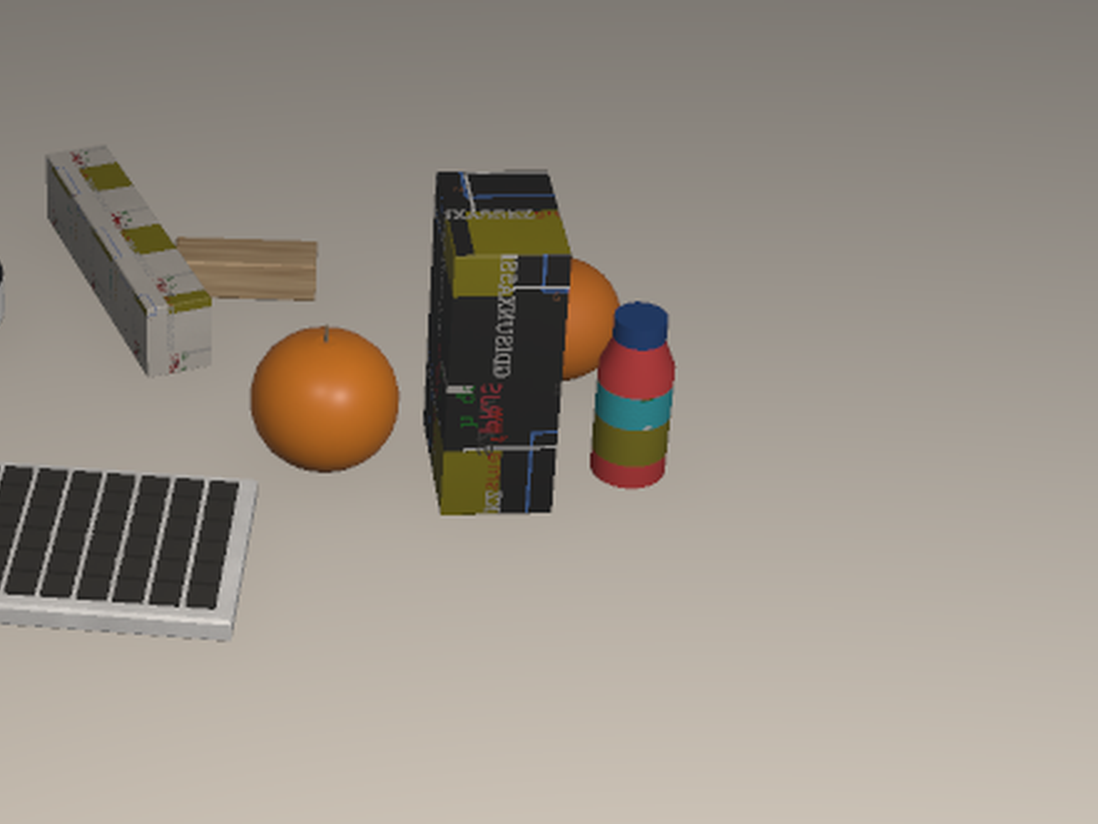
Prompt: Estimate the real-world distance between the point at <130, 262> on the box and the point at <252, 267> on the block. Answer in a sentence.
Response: In the real scene, the point at <130, 262> on the box and the point at <252, 267> on the block are separated by 9 cm, point to point.

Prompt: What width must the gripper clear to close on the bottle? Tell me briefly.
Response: For the bottle, the width is 4 cm.

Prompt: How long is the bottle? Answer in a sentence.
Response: The overall length of the bottle works out to 11 cm.

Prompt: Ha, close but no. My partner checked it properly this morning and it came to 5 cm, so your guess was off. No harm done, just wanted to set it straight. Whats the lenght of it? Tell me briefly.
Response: The longest visible dimension of the bottle is 5 cm.

